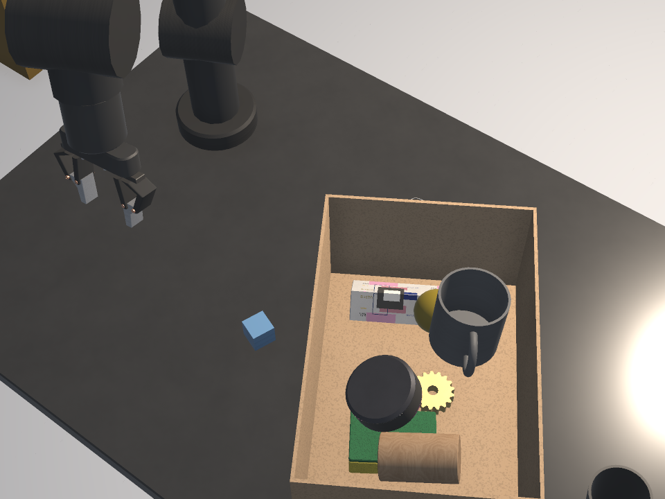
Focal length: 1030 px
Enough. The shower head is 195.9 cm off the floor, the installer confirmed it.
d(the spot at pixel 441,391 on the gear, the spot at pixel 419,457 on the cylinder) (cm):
15.5
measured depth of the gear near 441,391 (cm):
128.4
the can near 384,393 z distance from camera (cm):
116.9
